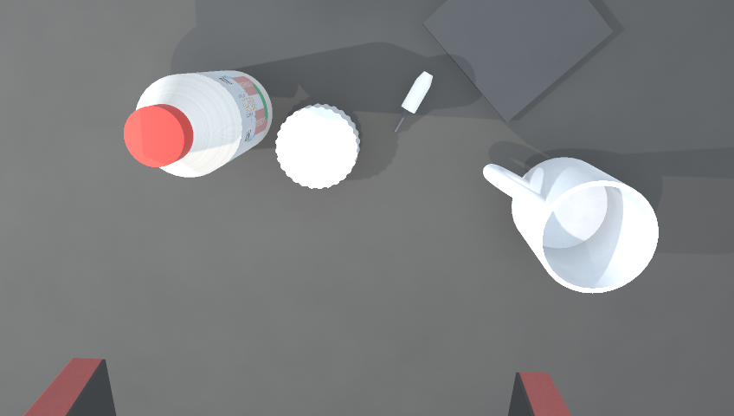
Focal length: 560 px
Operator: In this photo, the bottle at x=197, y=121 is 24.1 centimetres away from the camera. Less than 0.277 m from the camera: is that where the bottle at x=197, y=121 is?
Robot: Yes.
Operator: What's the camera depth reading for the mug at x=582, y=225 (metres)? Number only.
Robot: 0.339
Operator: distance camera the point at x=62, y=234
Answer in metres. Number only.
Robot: 0.362
